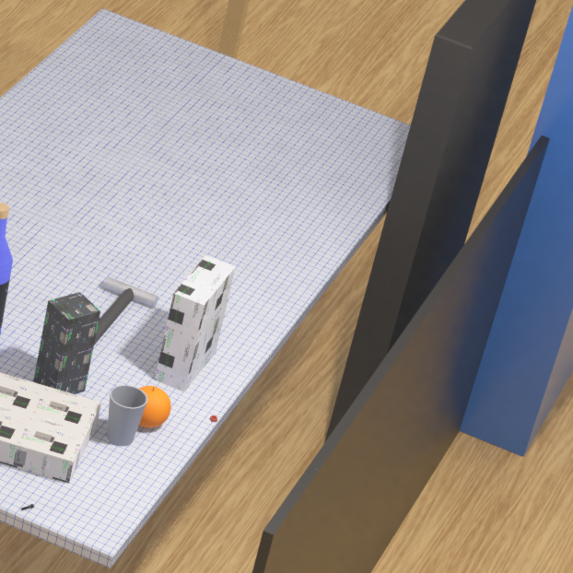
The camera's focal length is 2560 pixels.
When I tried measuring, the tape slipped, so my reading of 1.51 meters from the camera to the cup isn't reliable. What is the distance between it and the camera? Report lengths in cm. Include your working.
Real size ≈ 5.9 cm
Edge pixels: (109, 414), (141, 417)
Size in pixels = √((141 - 109)² + (417 - 414)²) = 32 px
Distance = focal length · real size / size in pixels = 2560 · 5.9 / 32 = 472.0 cm
